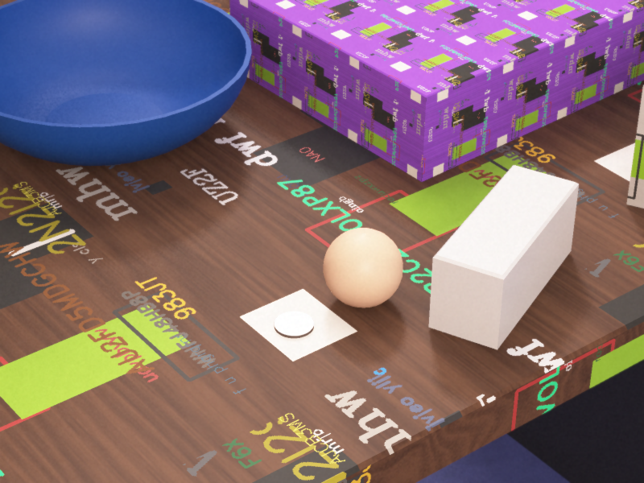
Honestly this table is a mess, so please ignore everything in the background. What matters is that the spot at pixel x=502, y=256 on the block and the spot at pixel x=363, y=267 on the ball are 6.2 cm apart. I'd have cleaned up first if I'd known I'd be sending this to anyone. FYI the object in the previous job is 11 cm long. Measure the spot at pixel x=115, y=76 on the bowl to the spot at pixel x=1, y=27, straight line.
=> It comes to 6.9 cm.
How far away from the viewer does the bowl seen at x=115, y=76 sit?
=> Depth: 89.8 cm.
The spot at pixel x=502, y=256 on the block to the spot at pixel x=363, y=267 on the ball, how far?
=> Straight line: 6.2 cm.
